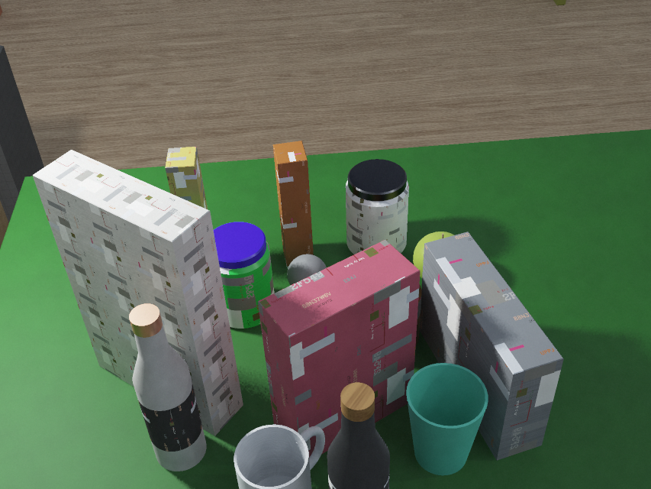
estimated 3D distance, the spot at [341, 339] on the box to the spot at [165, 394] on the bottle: 19.1 cm.
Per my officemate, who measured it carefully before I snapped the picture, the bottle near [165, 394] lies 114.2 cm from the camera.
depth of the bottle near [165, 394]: 114.2 cm.
